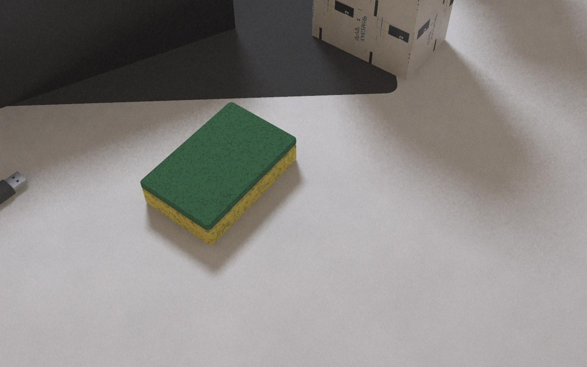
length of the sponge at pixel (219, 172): 0.1 m.
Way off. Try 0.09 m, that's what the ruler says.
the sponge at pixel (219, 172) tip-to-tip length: 0.09 m.
